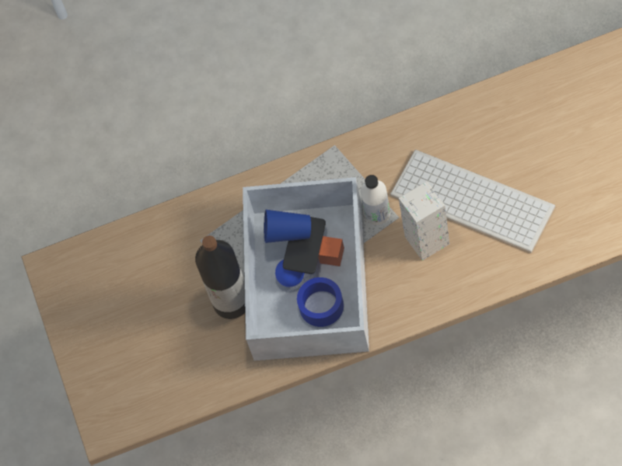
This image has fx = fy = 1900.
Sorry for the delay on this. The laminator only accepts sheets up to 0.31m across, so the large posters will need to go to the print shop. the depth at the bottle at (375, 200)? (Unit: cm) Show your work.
Physical span: about 5.8 cm
Opposite edges: (362, 202), (387, 197)
Apparent span = sqrt((387 - 362)^2 + (202 - 197)^2) = 25 px
Depth = focal length * physical span / apparent span = 1900 * 5.8 / 25 = 440.8 cm
